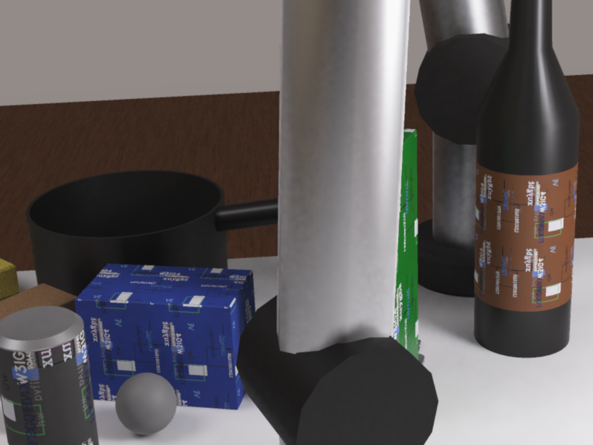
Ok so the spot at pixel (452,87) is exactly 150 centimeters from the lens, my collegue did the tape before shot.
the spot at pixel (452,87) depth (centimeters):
150
